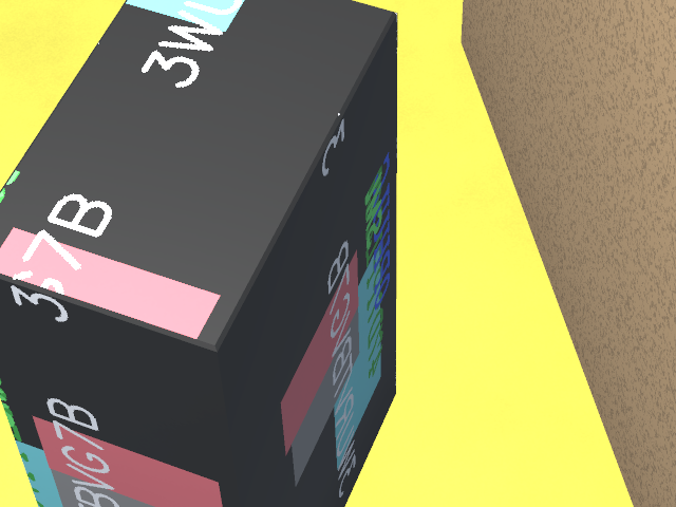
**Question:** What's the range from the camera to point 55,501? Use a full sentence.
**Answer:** Point 55,501 has a depth from the camera of 41.7 cm.

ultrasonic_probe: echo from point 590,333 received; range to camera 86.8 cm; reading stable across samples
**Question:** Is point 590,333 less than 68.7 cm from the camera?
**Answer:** nope

